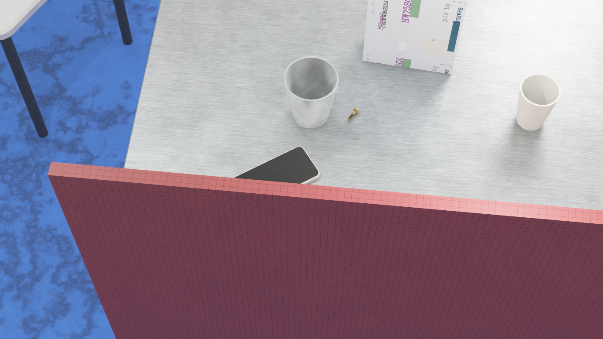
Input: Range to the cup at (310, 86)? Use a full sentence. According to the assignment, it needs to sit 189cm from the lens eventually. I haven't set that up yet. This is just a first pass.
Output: The camera sees the cup at (310, 86) at a depth of 173cm.
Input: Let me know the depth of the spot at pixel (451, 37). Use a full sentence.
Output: In camera coordinates, the spot at pixel (451, 37) has a depth of 169cm.
